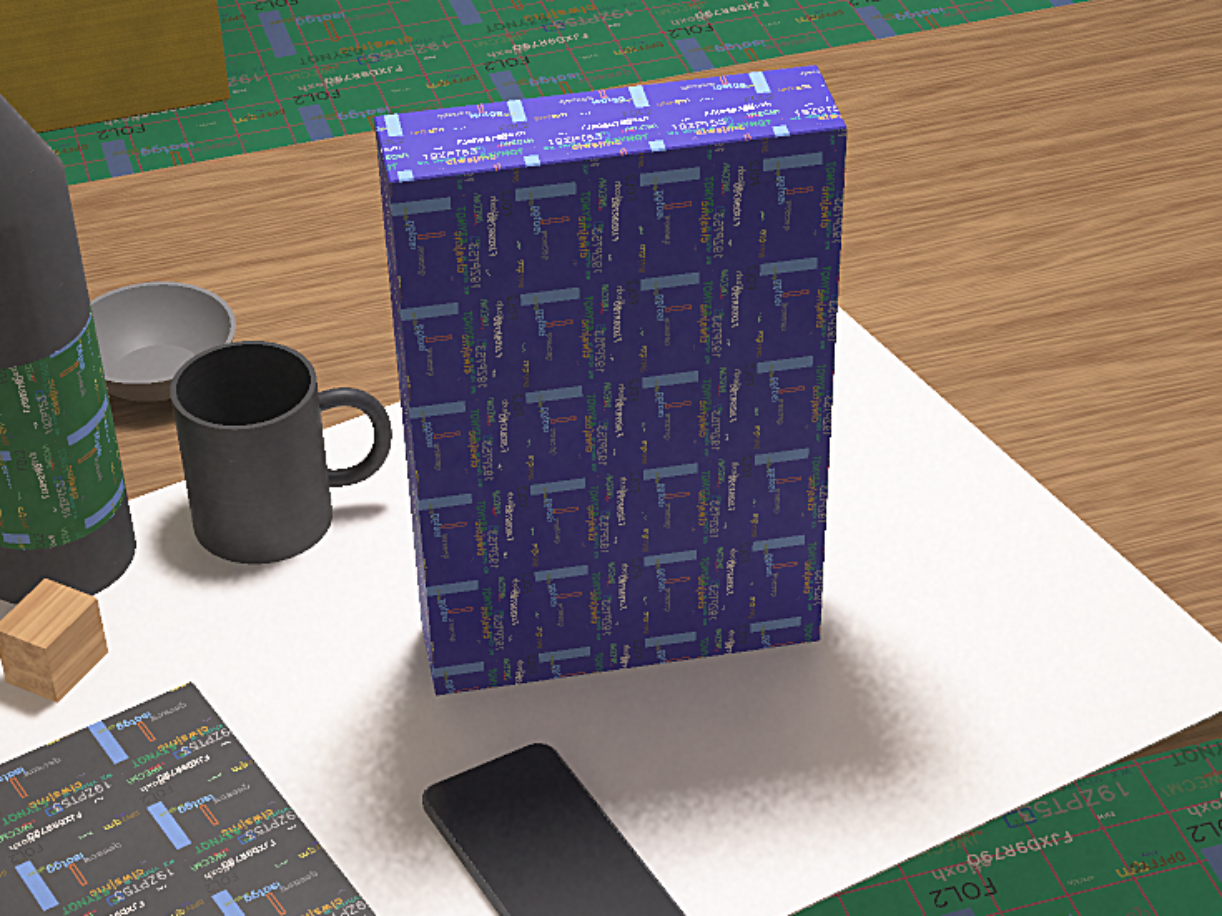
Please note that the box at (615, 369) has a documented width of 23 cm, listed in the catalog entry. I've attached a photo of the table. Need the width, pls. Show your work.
Physical size ≈ 23.0 cm, as given
So the width is 23.0 cm.
